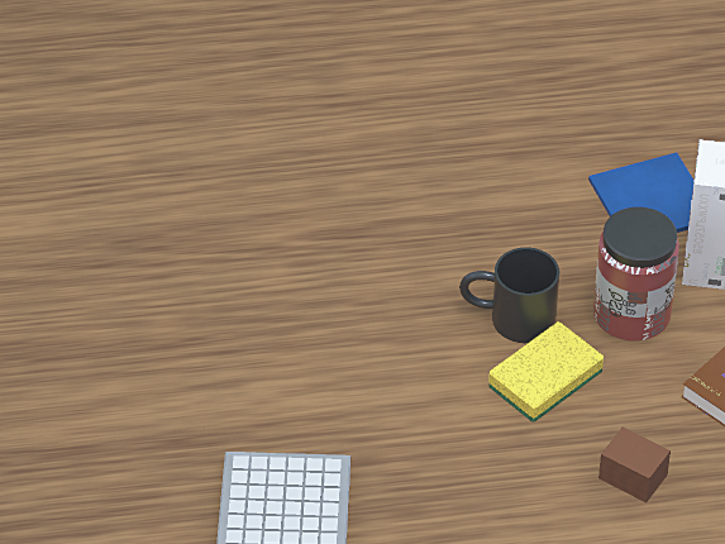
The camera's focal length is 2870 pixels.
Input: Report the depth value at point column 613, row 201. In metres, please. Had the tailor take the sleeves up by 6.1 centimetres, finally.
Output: 3.21m
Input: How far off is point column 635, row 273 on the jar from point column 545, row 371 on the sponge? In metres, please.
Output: 0.14m
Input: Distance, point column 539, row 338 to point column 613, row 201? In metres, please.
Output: 0.24m
